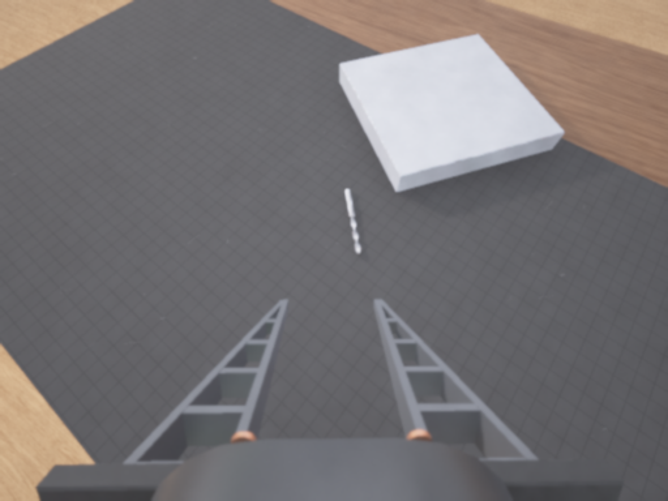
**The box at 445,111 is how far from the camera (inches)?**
12.1 inches

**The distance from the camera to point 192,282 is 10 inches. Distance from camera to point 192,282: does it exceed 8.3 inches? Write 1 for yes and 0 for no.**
1

